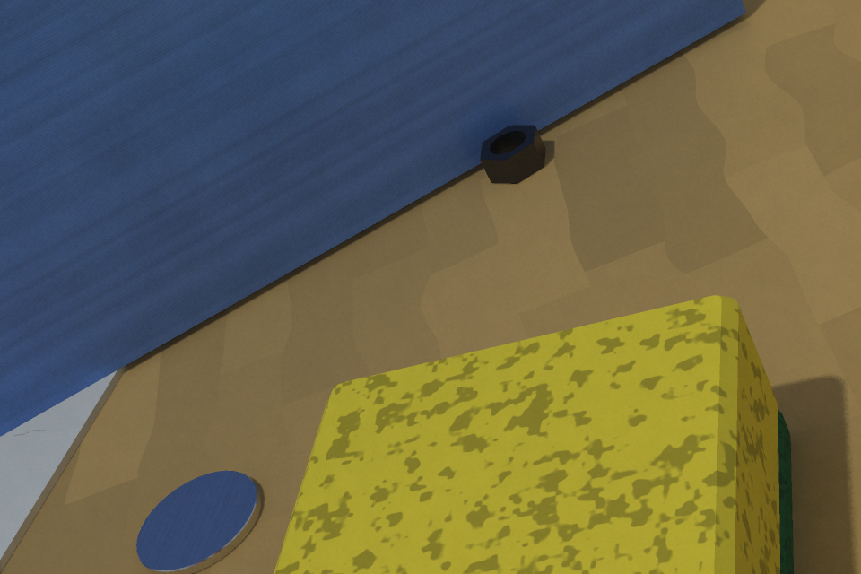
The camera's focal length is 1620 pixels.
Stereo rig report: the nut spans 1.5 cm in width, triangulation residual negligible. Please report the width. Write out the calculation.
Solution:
Actual size ≈ 1.5 cm (your figure)
No estimate is needed, so the answer is 1.5 cm.
